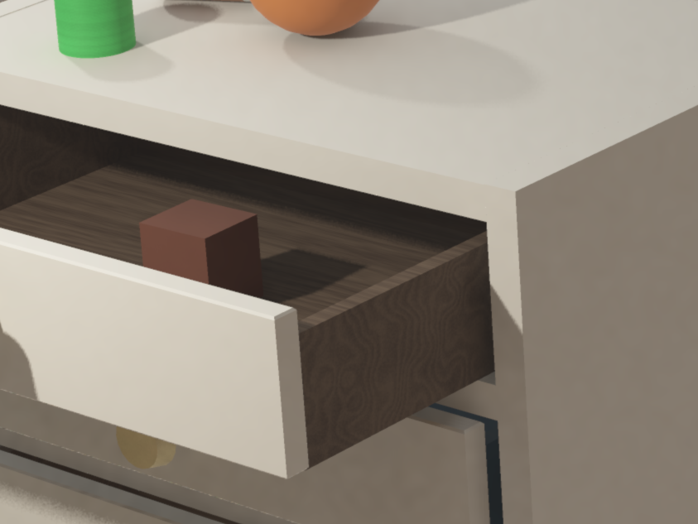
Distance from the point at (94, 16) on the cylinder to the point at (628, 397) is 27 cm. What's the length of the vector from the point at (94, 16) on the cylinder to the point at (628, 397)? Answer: 27 cm
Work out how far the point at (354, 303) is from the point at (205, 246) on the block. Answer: Approximately 13 cm
